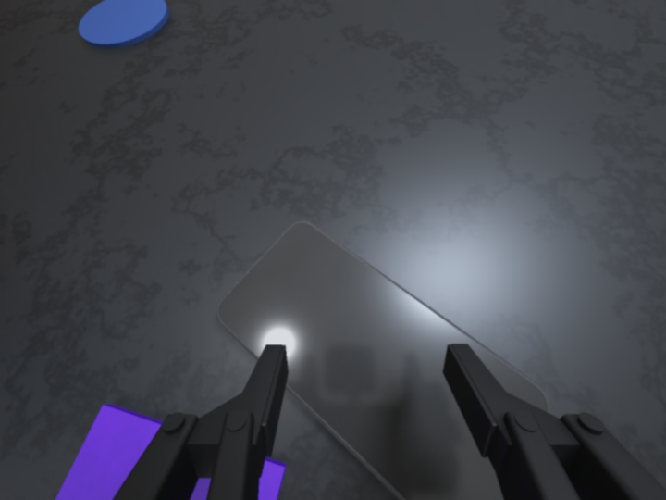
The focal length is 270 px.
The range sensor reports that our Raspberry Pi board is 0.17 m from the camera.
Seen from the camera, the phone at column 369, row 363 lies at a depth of 0.127 m.
